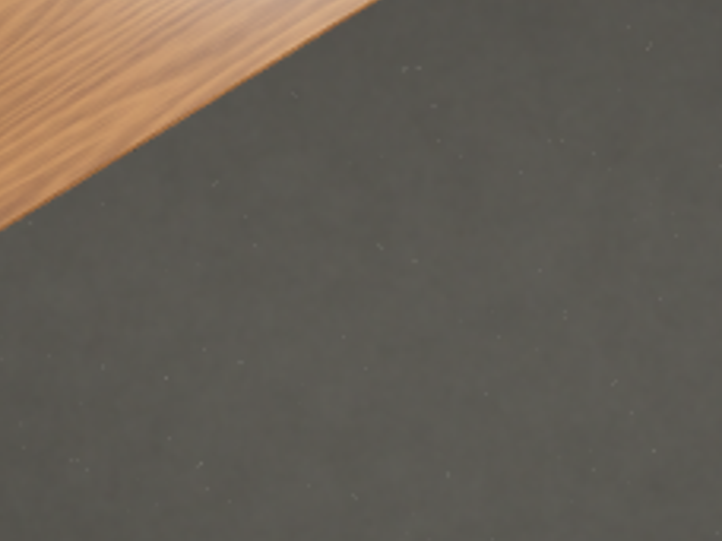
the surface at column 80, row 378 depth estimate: 1323 mm.
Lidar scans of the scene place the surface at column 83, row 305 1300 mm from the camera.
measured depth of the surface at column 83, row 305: 1300 mm.
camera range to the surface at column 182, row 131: 1215 mm.
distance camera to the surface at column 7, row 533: 1429 mm.
